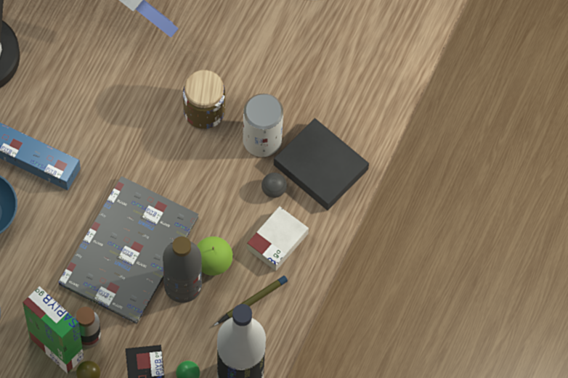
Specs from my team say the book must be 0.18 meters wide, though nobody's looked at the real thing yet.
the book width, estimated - 0.14 meters
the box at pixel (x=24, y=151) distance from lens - 4.19 meters
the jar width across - 0.07 meters
